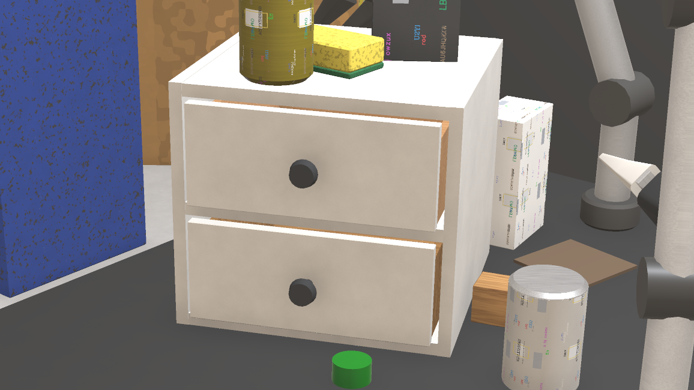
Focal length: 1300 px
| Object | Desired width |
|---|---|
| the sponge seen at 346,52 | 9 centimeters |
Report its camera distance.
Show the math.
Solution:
True size ≈ 7.2 cm
Opposite edges: (313, 48), (382, 61)
Size in pixels = √((382 − 313)² + (61 − 48)²) = 70 px
Depth = focal length × true size / size in pixels = 1300 × 7.2 / 70 = 133.7 cm
